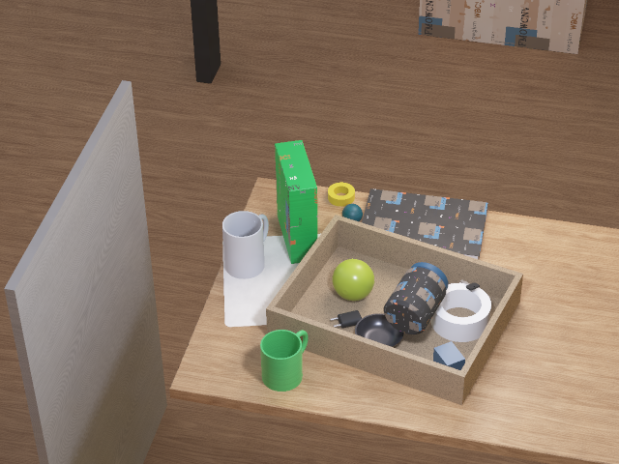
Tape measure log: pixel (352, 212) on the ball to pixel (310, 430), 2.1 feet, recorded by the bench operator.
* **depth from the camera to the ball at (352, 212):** 7.4 feet
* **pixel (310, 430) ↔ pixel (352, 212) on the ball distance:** 2.1 feet
